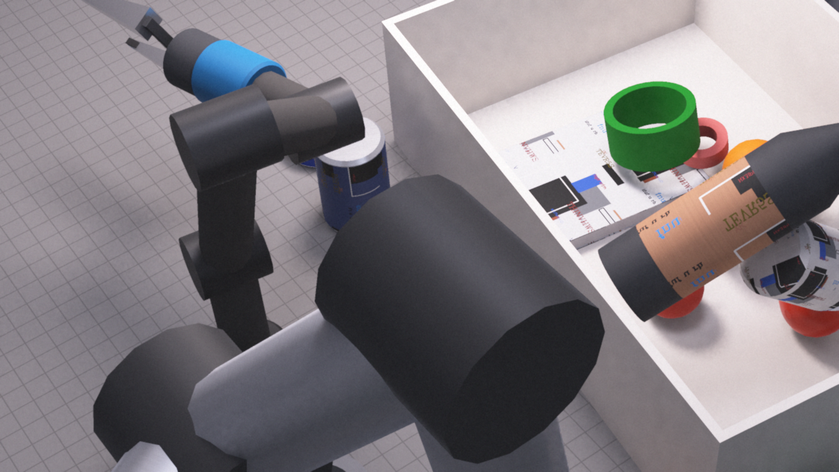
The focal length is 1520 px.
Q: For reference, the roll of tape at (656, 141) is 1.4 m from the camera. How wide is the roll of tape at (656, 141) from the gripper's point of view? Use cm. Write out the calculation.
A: Depth = 140.0 cm (your figure)
Edges: (607, 132), (698, 120)
Apparent size = sqrt((698 - 607)**2 + (132 - 120)**2) = 92 px
True size = depth * apparent size / focal length = 140.0 * 92 / 1520 = 8.5 cm
